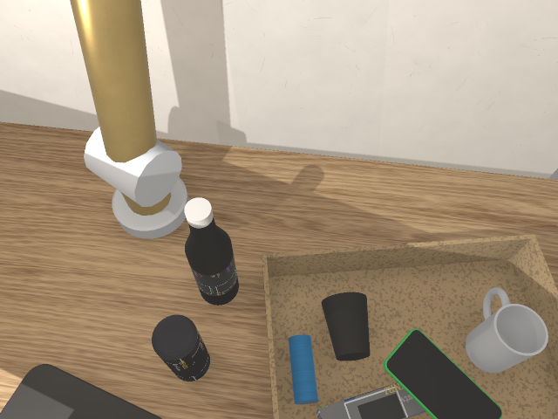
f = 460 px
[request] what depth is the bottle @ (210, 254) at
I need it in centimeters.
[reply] 55.9 centimeters
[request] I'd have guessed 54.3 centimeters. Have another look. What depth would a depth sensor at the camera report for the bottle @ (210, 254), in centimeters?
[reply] 55.9 centimeters
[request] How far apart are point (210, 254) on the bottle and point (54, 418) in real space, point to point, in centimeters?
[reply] 30.6 centimeters
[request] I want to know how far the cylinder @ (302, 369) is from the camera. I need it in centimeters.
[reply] 61 centimeters
